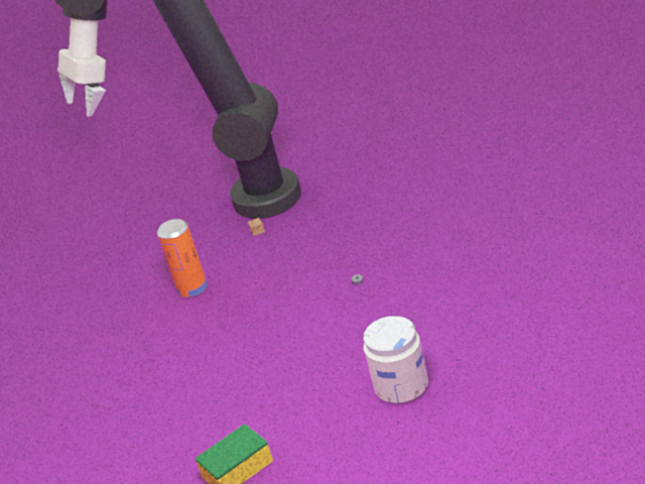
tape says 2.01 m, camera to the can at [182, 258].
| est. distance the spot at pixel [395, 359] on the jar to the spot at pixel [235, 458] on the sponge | 0.26 m |
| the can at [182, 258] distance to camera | 2.01 m |
